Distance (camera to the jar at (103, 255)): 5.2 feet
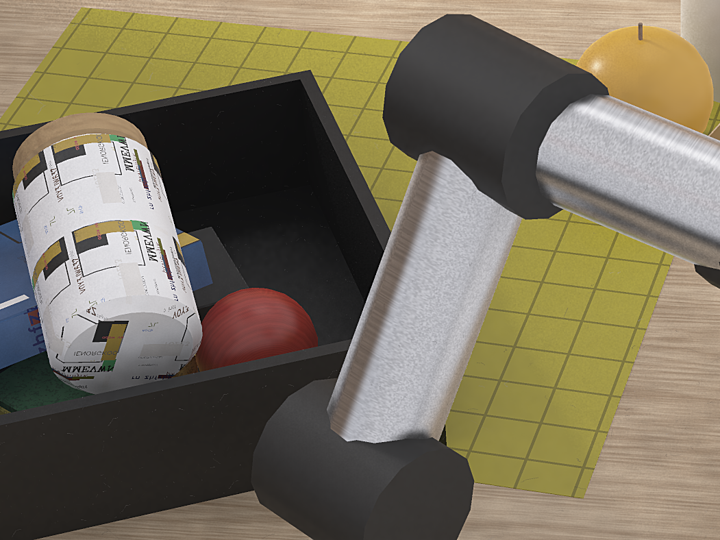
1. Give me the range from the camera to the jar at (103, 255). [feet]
5.2 feet.
